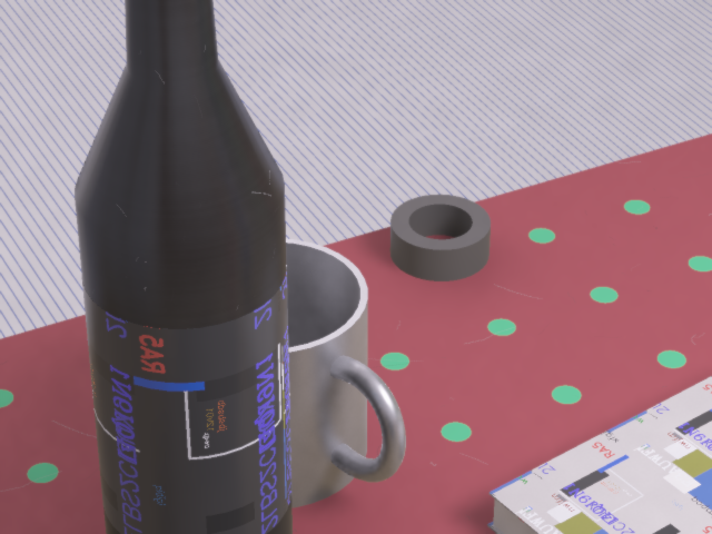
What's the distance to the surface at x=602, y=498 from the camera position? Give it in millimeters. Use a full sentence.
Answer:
The z-distance from the camera to the surface at x=602, y=498 is 849 millimetres.
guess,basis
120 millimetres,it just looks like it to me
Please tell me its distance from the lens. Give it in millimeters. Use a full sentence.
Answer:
Seen from the camera, the surface at x=602, y=498 lies at a depth of 849 millimetres.
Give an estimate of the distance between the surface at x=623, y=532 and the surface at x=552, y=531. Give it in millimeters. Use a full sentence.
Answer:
The straight-line distance between the surface at x=623, y=532 and the surface at x=552, y=531 is 29 millimetres.
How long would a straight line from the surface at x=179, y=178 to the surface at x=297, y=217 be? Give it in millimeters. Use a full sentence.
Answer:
Measured in 3D, the distance from the surface at x=179, y=178 to the surface at x=297, y=217 is 1901 millimetres.
